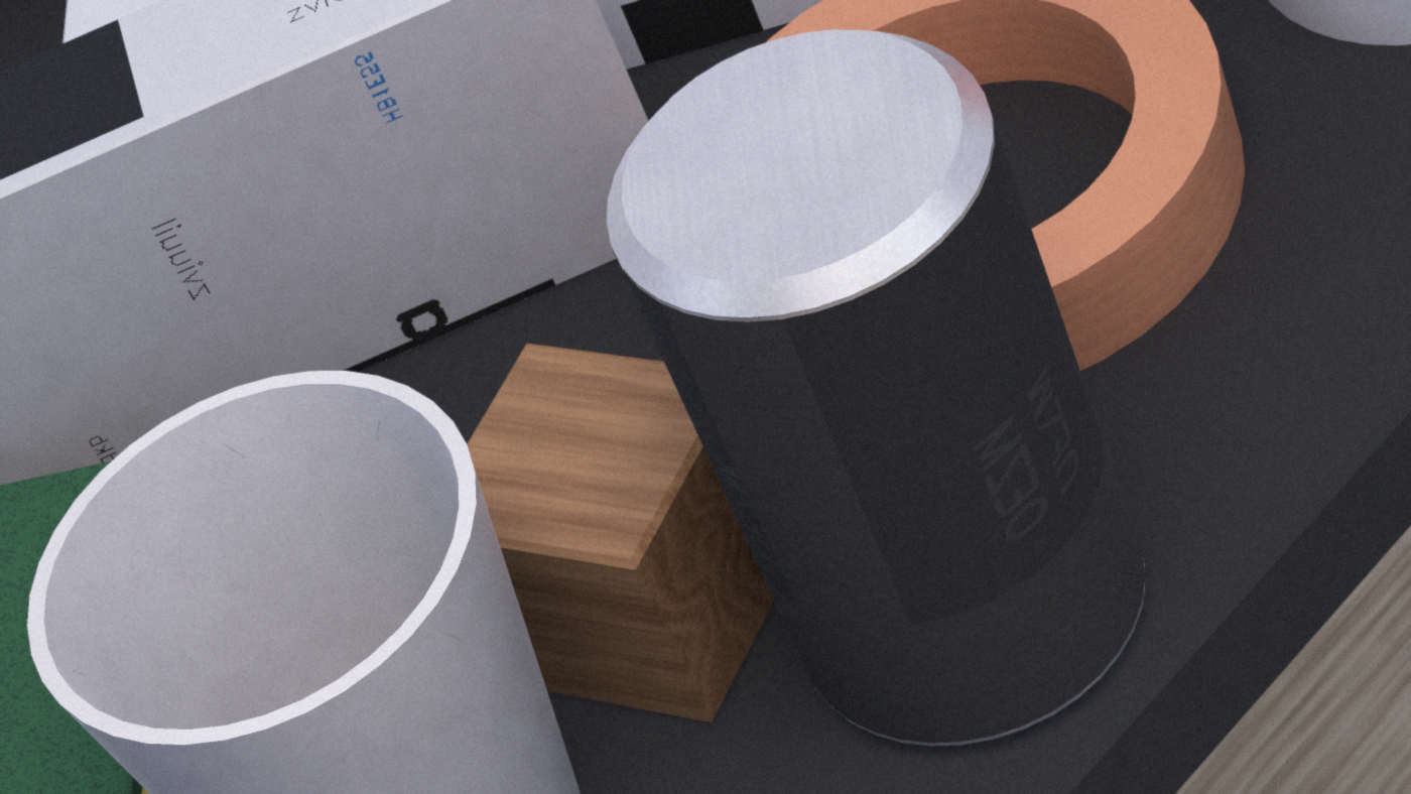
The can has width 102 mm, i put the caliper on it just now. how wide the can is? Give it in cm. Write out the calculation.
True size = 10.2 cm, as given
No estimate is needed, so the answer is 10.2 cm.
